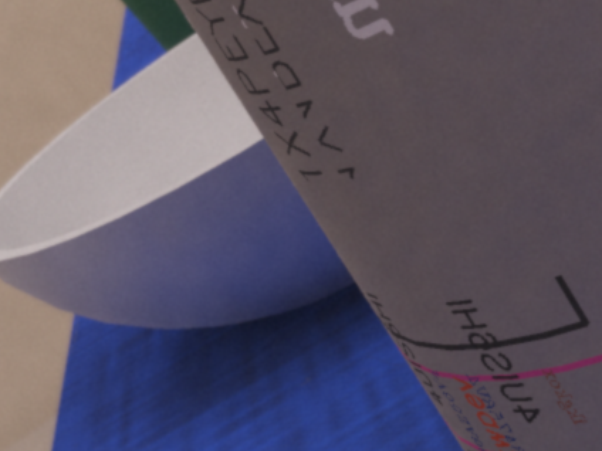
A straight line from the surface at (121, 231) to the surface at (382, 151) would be 12 centimeters long.
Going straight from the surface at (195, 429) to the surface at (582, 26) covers 15 centimeters.
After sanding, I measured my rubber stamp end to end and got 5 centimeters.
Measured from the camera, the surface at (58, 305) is 28 centimeters away.
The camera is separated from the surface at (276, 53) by 14 centimeters.
